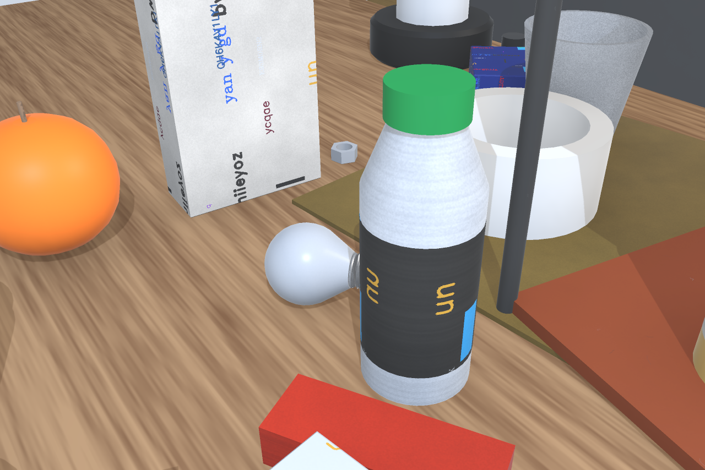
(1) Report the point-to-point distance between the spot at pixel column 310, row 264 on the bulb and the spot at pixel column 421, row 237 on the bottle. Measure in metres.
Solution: About 0.085 meters
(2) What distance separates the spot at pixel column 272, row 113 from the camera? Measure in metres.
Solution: About 0.39 meters
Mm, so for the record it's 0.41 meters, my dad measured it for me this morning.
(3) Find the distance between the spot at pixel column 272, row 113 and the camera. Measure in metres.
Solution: 0.41 meters
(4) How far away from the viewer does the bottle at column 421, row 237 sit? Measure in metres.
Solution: About 0.238 meters
